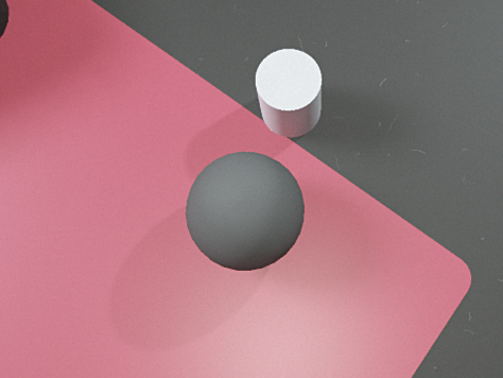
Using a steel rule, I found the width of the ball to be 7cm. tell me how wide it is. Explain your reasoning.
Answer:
Actual size = 7.0 cm (as stated)
There's nothing to calculate: the width is 7.0 cm.
